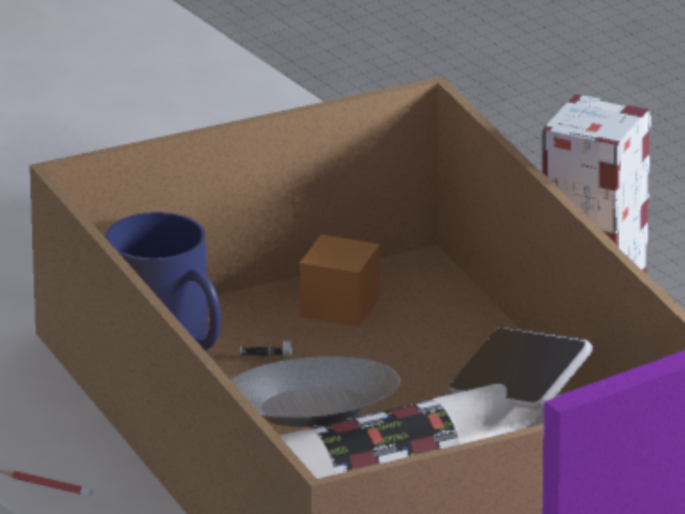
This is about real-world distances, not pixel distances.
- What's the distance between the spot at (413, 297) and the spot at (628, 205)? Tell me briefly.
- Around 0.8 feet.
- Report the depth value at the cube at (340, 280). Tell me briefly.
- Around 17.4 feet.
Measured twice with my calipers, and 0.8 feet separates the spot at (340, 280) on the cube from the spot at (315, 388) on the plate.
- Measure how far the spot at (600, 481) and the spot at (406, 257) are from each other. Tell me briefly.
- Straight line: 3.8 feet.
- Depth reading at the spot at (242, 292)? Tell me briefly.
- The depth is 17.8 feet.
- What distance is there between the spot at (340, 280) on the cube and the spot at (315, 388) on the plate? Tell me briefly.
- It comes to 0.8 feet.
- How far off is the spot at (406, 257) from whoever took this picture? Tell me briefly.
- Depth: 18 feet.
